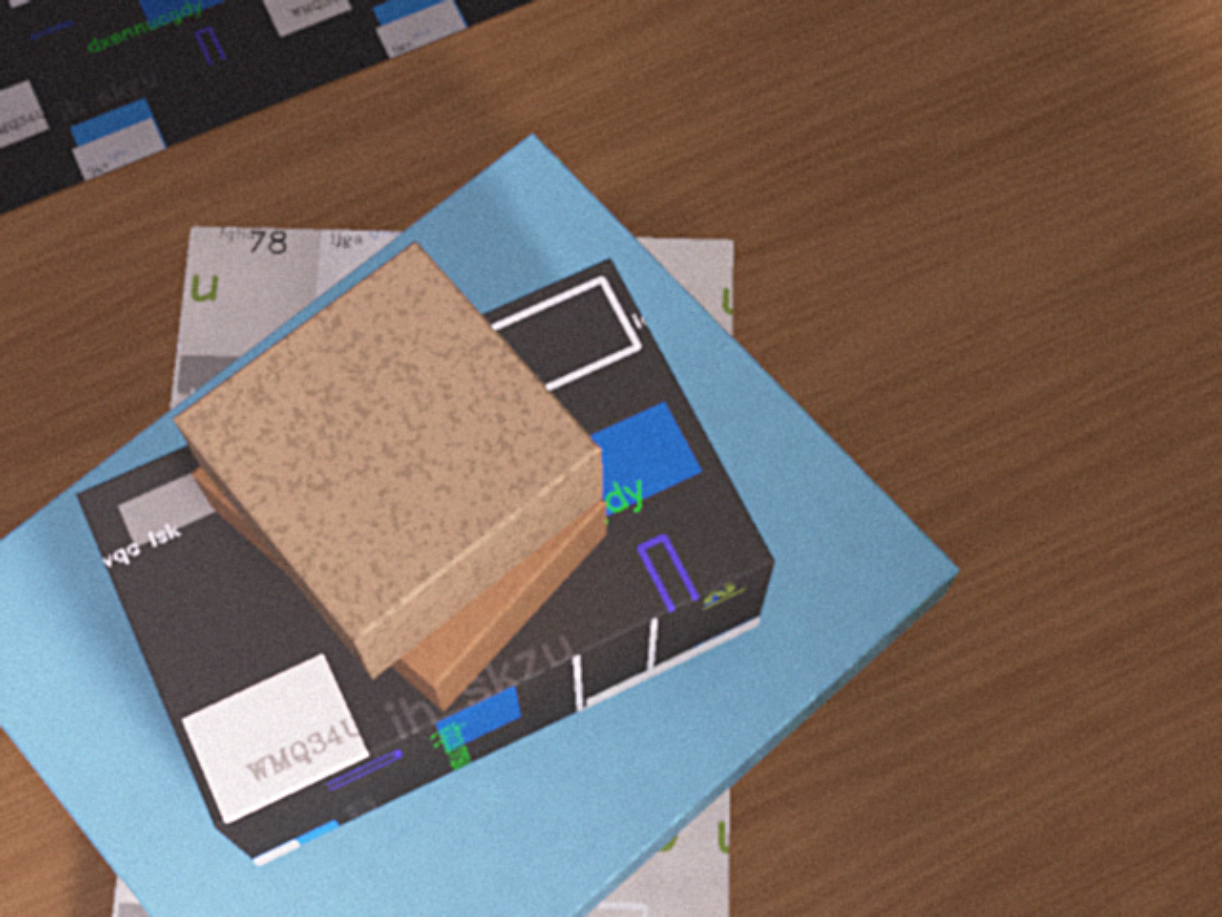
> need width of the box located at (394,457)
about 64 millimetres
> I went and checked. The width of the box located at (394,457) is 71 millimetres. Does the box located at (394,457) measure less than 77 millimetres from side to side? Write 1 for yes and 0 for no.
1
